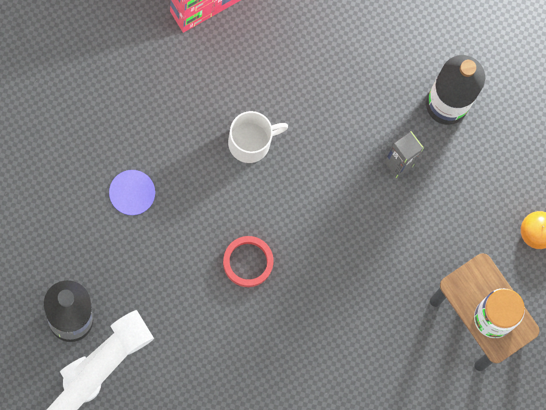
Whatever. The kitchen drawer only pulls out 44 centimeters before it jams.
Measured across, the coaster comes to 9 centimeters.
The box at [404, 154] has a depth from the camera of 447 centimeters.
